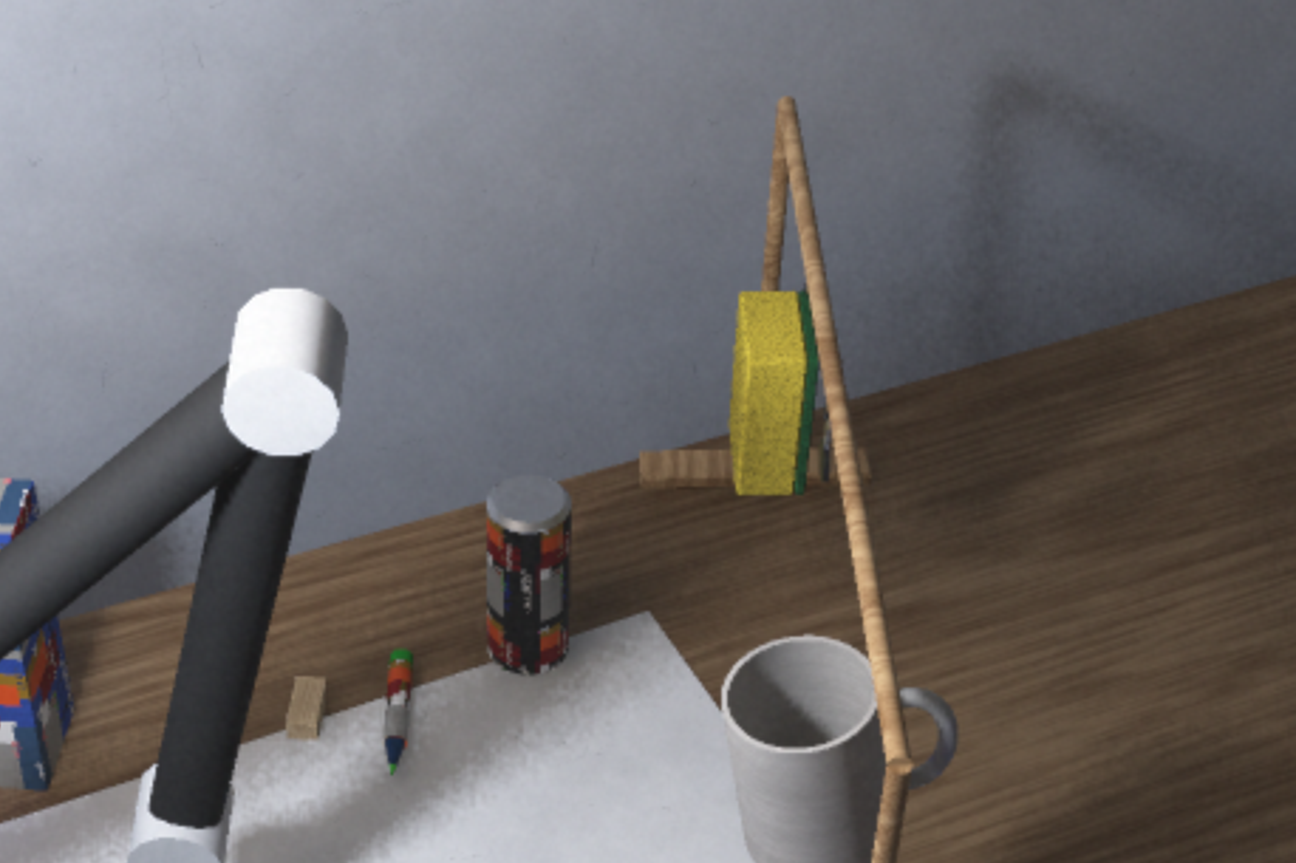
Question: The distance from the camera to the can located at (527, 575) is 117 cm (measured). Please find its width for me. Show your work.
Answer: Distance from the camera = 117.0 cm (given)
Endpoints: (488, 575), (570, 575)
Size in the image = 570 - 488 = 82 px
Focal length ~ 2510 px
Physical size = distance from the camera * size in the image / focal length = 117.0 * 82 / 2510 = 3.8 cm
